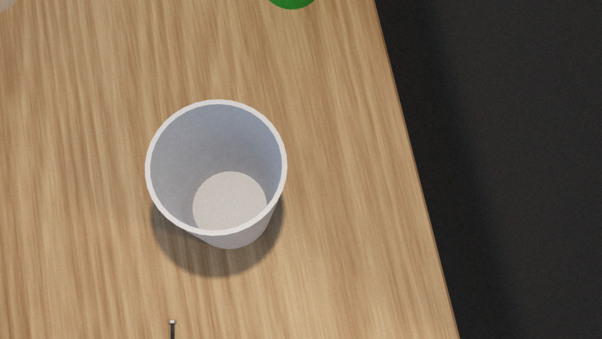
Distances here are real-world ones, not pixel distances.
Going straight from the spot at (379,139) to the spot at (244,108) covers 14 centimeters.
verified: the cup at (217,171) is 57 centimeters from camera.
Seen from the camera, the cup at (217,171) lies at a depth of 57 centimeters.
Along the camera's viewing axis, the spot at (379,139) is 58 centimeters out.
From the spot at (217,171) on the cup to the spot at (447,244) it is 24 centimeters.
